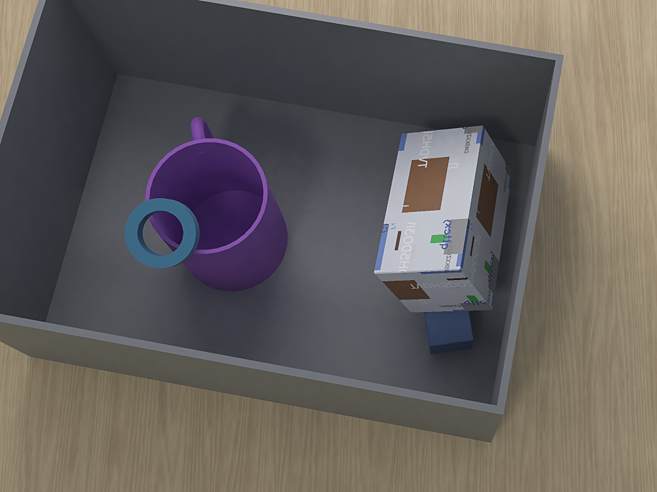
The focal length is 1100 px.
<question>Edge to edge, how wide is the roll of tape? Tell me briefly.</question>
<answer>I'd estimate 52mm.</answer>
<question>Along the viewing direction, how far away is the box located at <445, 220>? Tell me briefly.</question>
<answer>The box located at <445, 220> sits about 813mm away.</answer>
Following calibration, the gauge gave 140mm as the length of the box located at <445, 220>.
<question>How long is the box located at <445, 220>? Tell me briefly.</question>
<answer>That's given as 140mm.</answer>
